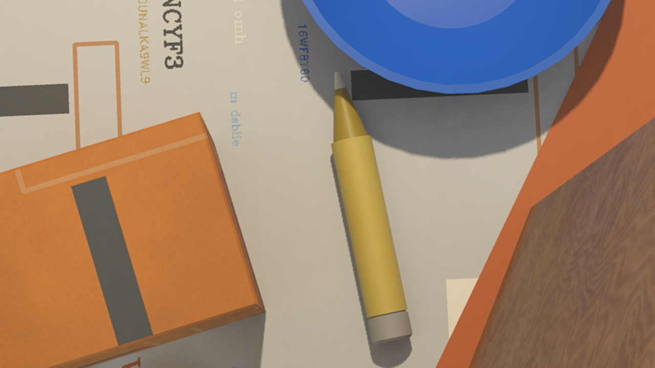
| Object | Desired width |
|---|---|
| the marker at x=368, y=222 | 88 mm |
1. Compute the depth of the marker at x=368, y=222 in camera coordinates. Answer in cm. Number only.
63.2
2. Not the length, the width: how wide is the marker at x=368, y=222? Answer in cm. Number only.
1.4
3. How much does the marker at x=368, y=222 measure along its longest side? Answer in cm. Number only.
9.6
